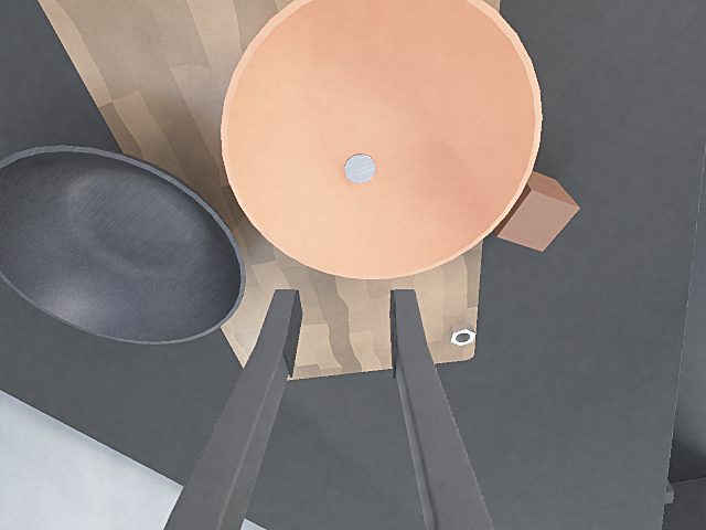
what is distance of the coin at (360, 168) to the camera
243 mm
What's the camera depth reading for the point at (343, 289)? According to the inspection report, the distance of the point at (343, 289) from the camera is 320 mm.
320 mm
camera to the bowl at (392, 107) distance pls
224 mm
